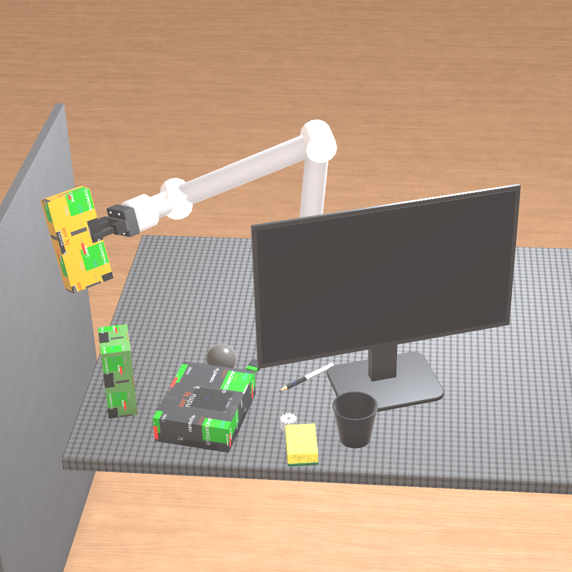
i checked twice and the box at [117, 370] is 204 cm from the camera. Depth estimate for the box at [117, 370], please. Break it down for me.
Depth ≈ 204.0 cm (from the question)
There's nothing to calculate: the depth is 204.0 cm.
